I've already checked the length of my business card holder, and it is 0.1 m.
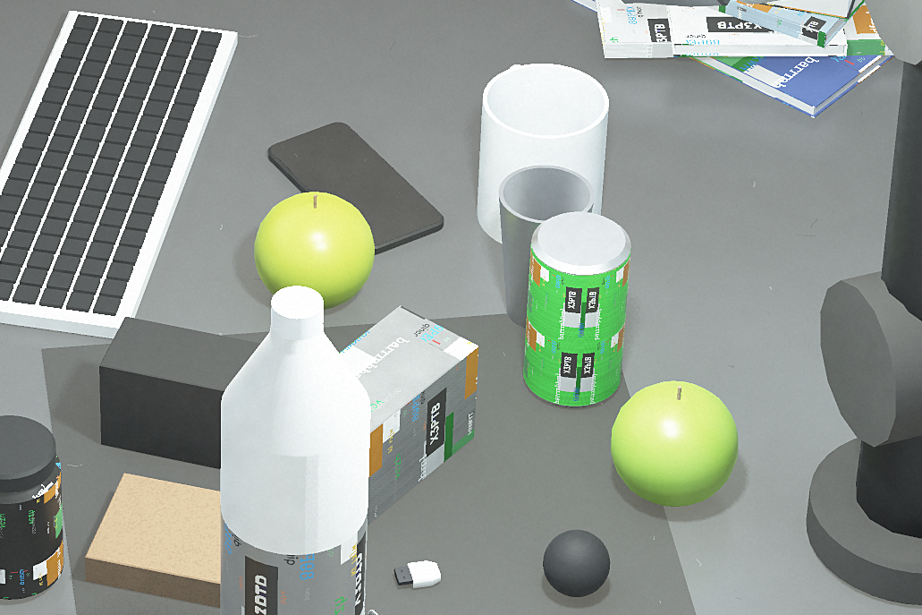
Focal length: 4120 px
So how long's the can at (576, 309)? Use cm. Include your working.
Distance ≈ 274.9 cm
Endpoints: (571, 406), (583, 212)
Size in the image = √((583 - 571)² + (406 - 212)²) = 194 px
Real size = distance × size in the image / focal length = 274.9 × 194 / 4120 = 12.9 cm
